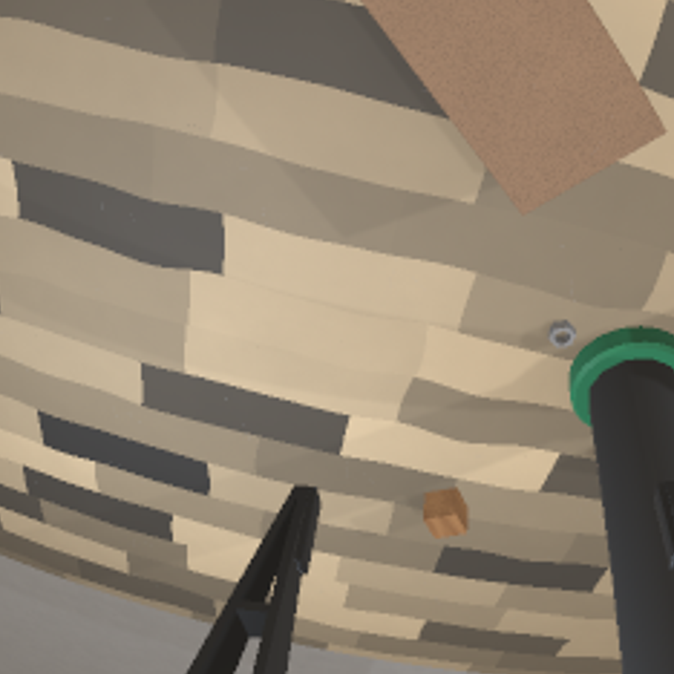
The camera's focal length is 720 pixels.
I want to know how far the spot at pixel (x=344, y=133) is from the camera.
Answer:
0.403 m
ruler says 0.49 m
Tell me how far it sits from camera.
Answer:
0.49 m
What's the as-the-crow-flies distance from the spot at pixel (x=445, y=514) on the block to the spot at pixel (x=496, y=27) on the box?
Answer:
0.47 m
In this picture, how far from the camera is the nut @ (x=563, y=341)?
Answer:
0.561 m
